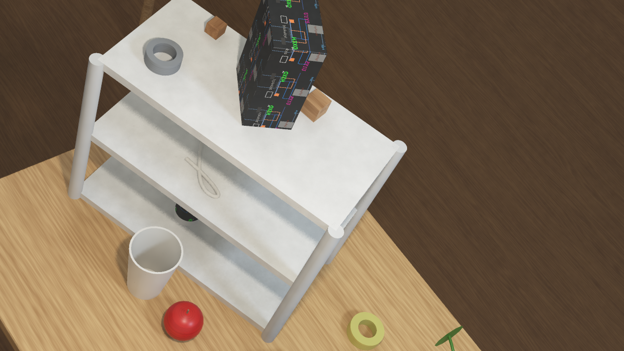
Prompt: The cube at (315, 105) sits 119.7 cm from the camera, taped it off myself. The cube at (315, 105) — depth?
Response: That's given as 119.7 cm.

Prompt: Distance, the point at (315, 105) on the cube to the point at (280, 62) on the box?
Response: 13.6 cm

